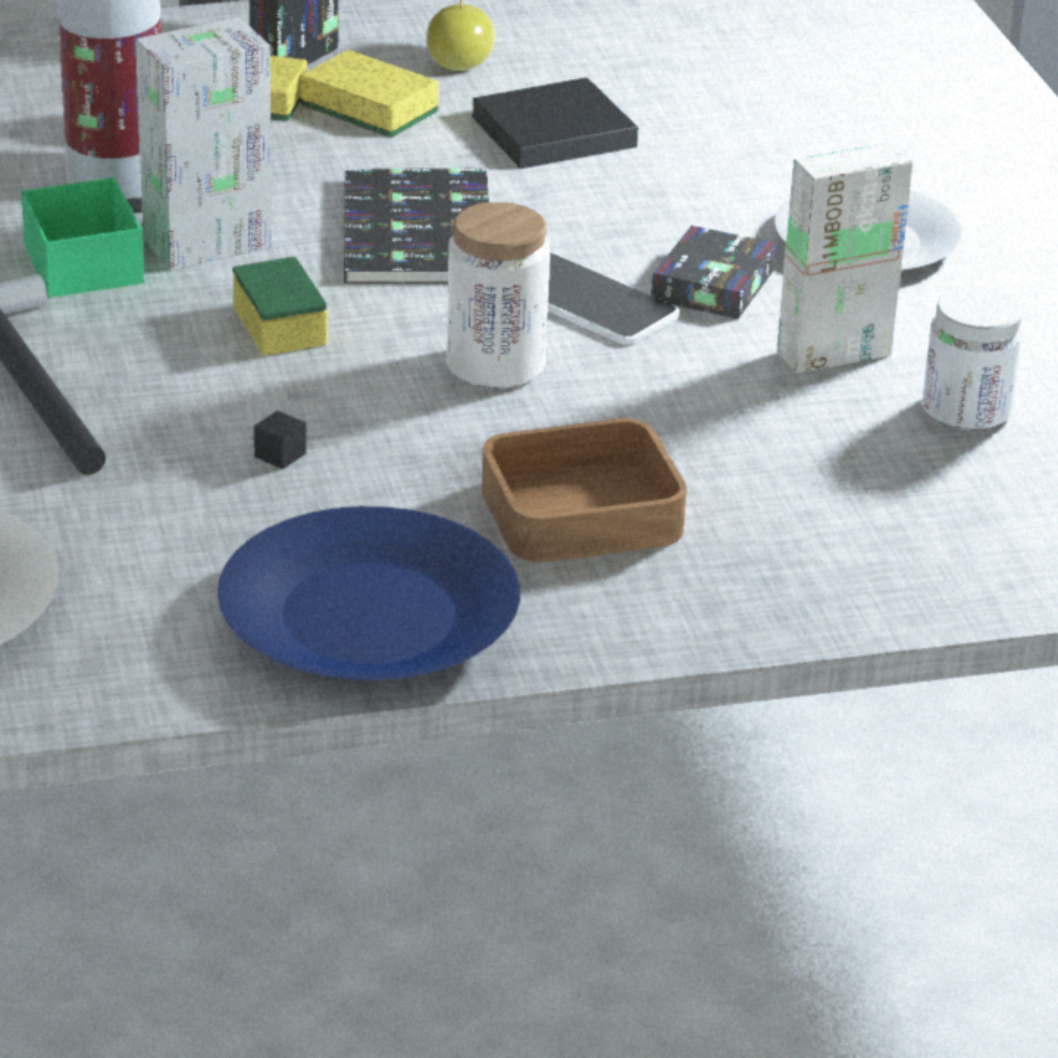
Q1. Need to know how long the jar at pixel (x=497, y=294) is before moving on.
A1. about 0.15 m

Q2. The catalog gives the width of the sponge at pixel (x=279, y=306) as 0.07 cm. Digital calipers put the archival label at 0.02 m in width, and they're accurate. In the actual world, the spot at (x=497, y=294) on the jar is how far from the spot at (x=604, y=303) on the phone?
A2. about 0.18 m

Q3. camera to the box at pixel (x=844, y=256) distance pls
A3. about 2.51 m

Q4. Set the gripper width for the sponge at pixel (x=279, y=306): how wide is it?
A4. About 0.07 m, going by the photo. Is 0.07 cm a typo?

